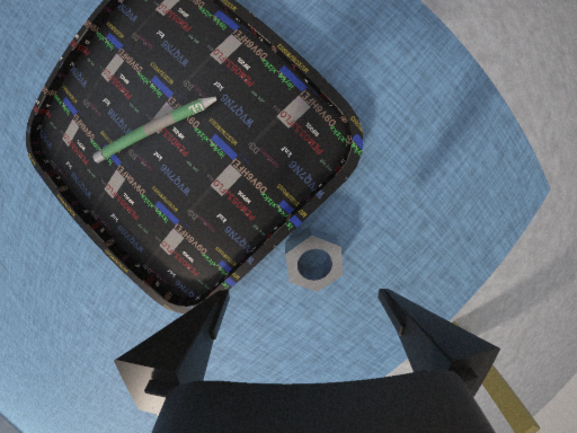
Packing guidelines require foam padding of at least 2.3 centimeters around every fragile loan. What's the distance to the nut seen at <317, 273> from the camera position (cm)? 16.4
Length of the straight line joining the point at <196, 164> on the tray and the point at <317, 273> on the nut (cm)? 9.8
